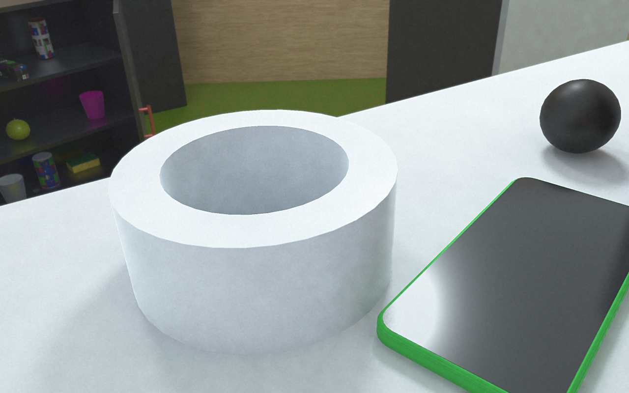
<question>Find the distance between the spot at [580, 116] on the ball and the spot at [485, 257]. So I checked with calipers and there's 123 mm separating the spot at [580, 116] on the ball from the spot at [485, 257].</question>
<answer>123 mm.</answer>
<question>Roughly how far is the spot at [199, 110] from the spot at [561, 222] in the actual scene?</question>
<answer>2556 mm.</answer>
